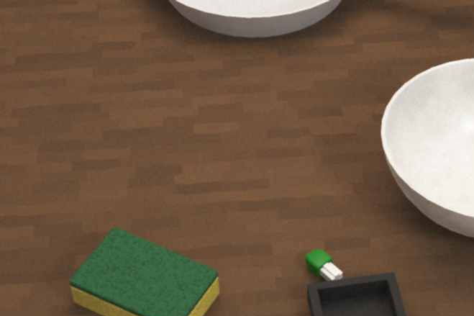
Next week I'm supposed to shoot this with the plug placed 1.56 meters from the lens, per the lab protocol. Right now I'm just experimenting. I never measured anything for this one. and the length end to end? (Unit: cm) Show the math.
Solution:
Depth ≈ 101.8 cm
Endpoints: (308, 253), (337, 279)
Size in the image = √((337 - 308)² + (279 - 253)²) = 39 px
Focal length ≈ 1240 px
Actual size = depth × size in the image / focal length = 101.8 × 39 / 1240 = 3.2 cm
